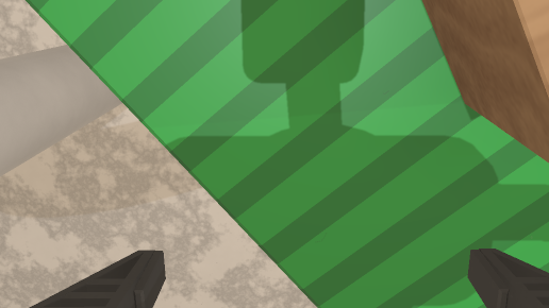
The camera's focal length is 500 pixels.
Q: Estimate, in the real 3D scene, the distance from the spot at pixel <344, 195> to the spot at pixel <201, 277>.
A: Close to 0.973 m.
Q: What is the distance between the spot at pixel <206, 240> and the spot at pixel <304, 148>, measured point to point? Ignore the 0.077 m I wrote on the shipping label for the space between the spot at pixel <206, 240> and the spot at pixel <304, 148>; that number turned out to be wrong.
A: Close to 0.929 m.
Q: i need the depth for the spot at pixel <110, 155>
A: It's roughly 1.02 m from the lens.
